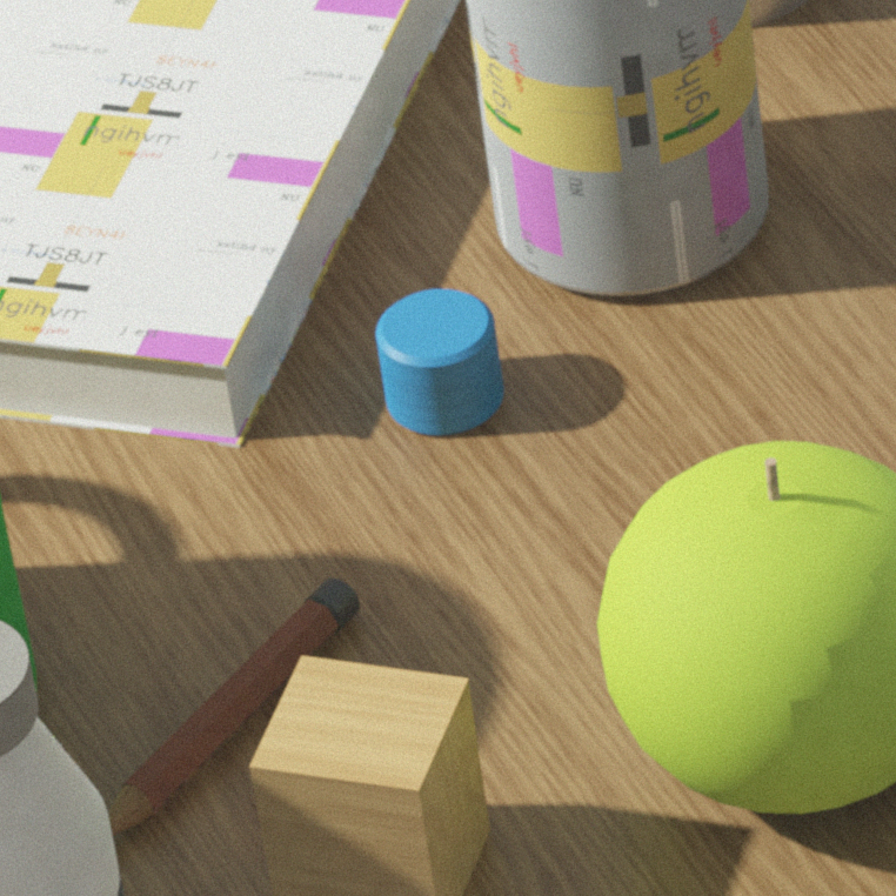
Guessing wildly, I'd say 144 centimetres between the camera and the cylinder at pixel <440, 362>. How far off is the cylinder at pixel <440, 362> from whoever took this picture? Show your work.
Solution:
True size ≈ 2.7 cm
Endpoints: (382, 370), (499, 353)
Size in the image = √((499 - 382)² + (370 - 353)²) = 118 px
Focal length ≈ 6540 px
Depth = focal length × true size / size in the image = 6540 × 2.7 / 118 = 149.6 cm
